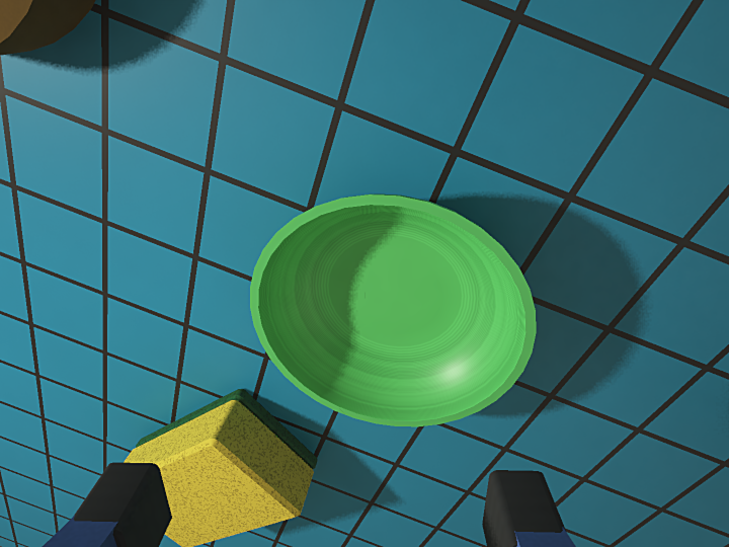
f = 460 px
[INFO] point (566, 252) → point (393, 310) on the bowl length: 6.2 centimetres
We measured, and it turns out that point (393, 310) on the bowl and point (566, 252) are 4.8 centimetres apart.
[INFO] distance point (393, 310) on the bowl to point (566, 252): 4.8 centimetres
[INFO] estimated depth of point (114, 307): 15.6 centimetres
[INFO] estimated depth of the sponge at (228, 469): 15.2 centimetres
